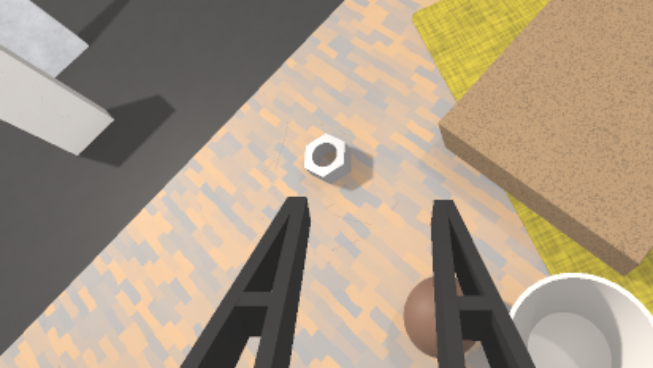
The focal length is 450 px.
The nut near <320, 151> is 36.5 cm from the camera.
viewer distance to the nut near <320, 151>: 36.5 cm
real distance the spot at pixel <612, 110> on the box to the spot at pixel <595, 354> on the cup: 14.7 cm
